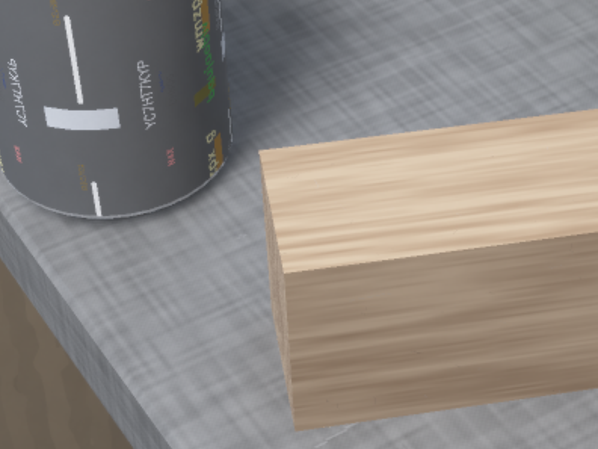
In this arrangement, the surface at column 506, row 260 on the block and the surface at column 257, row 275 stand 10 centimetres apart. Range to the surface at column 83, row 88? roughly 50.5 centimetres
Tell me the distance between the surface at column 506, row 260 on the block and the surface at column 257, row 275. 10 centimetres
